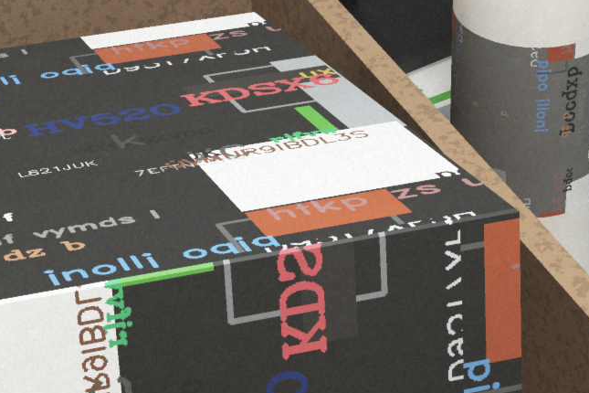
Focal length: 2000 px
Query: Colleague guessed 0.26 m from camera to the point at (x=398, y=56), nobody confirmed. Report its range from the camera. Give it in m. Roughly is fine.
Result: 0.92 m
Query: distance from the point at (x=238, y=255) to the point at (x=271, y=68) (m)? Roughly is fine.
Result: 0.16 m
